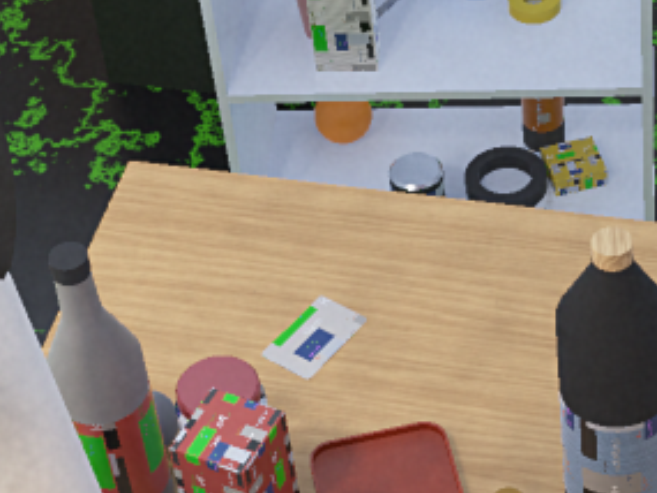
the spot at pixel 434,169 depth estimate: 3.33 meters.
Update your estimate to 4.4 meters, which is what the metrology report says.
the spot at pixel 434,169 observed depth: 4.4 meters.
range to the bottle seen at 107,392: 2.49 meters.
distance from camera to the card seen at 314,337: 2.85 meters.
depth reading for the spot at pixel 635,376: 2.39 meters.
